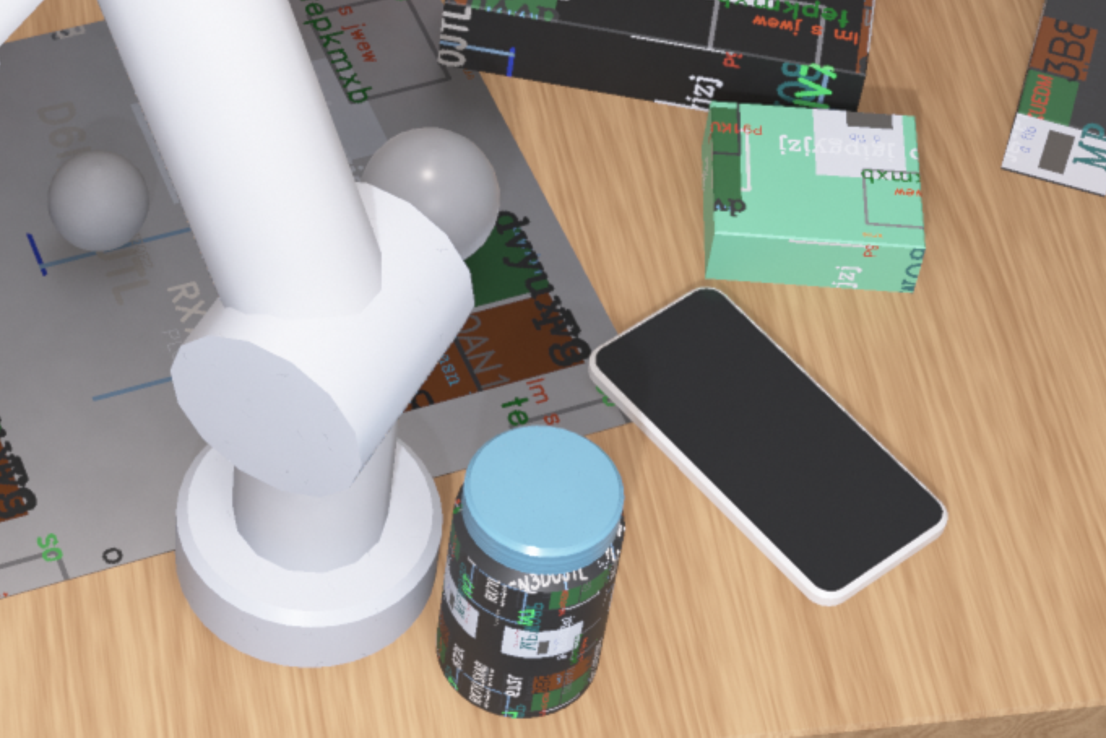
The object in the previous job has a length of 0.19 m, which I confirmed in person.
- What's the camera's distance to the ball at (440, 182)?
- 1.37 m.
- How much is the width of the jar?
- 0.06 m.
